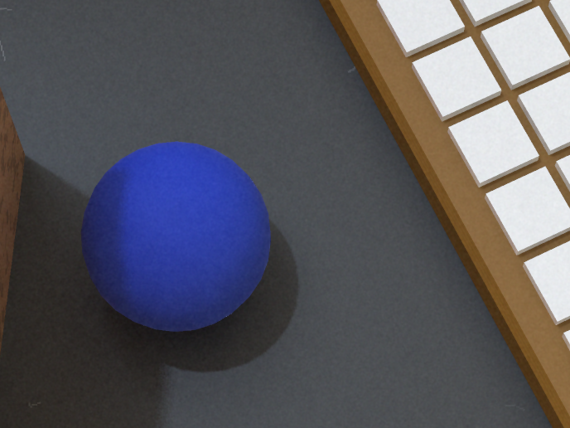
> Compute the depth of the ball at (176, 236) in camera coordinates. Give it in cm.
40.1 centimeters.
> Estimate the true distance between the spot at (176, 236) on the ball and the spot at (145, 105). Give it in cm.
6.7 centimeters.
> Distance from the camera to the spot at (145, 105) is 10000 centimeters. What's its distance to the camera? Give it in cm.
About 45.9 centimeters, going by the photo. Is 10000 centimeters a typo?
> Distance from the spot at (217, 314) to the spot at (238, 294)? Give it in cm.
0.7 centimeters.
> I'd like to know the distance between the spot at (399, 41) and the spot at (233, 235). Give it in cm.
7.4 centimeters.
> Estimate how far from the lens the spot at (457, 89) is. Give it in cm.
44.1 centimeters.
